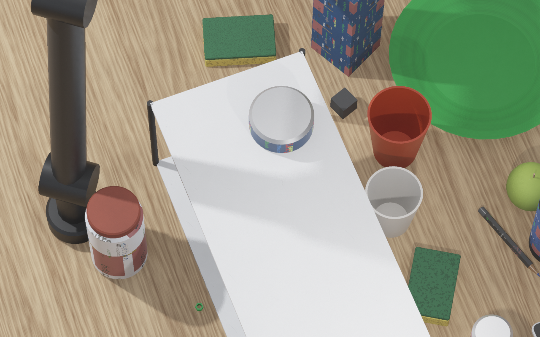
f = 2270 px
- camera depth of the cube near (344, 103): 10 ft
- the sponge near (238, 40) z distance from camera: 11 ft
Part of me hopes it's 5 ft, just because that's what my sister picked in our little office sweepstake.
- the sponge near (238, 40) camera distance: 11 ft
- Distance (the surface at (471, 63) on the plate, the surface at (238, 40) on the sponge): 1 ft
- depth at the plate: 11 ft
